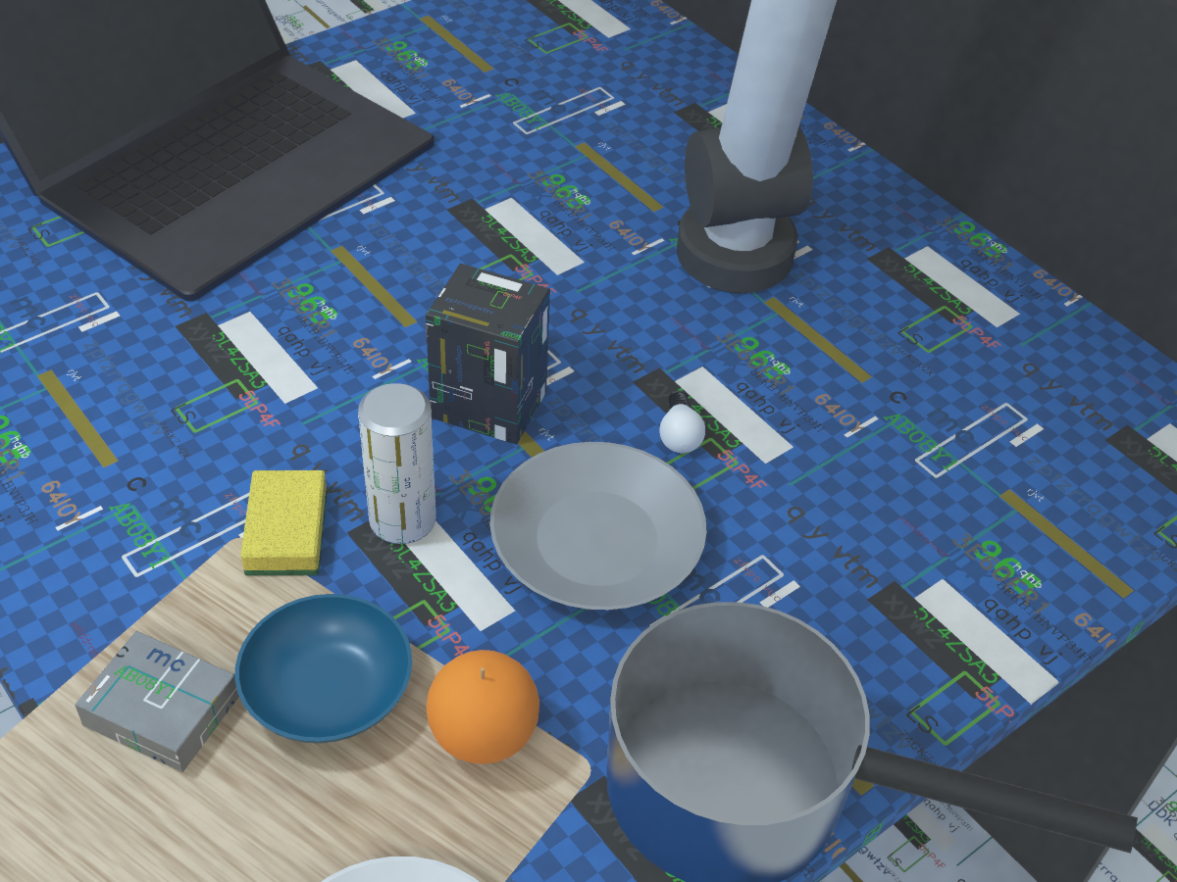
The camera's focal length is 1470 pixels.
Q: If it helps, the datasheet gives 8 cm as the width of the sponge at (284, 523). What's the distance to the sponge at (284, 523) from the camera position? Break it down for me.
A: Actual size = 8.0 cm (as stated)
Edges: (246, 519), (323, 527)
Size in the image = √((323 - 246)² + (527 - 519)²) = 77 px
Depth = focal length · actual size / size in the image = 1470 · 8.0 / 77 = 152.7 cm
